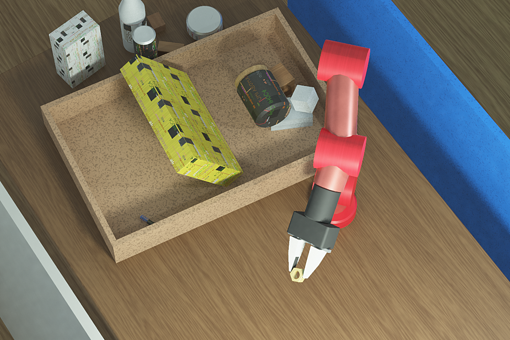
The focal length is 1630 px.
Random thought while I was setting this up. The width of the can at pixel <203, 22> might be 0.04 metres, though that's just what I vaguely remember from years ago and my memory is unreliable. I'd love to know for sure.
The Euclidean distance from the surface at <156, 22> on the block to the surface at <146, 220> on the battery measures 0.52 metres.
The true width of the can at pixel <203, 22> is 0.09 metres.
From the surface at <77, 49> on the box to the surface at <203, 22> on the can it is 0.33 metres.
